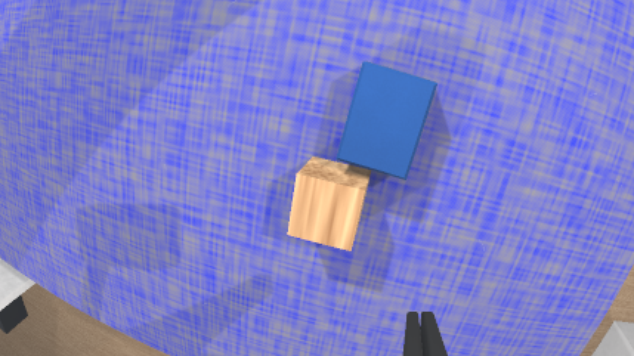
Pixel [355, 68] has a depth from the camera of 15.9 cm.
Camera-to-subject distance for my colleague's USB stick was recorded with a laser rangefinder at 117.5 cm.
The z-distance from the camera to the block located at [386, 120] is 14.2 cm.
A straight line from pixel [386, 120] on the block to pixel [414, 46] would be 3.9 cm long.
